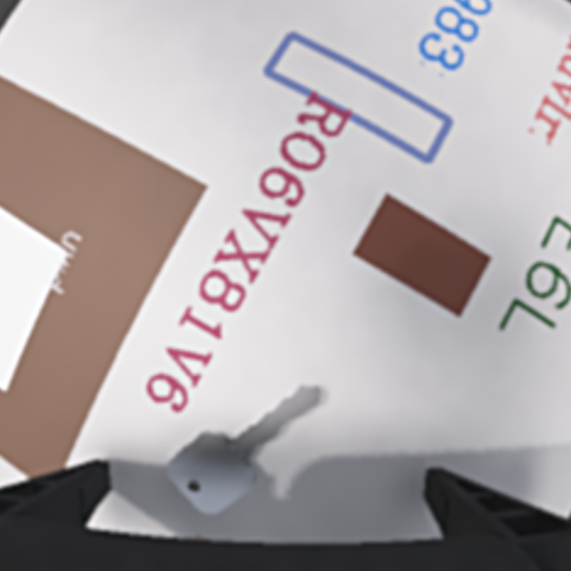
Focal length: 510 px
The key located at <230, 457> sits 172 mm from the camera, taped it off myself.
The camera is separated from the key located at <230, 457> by 172 mm.
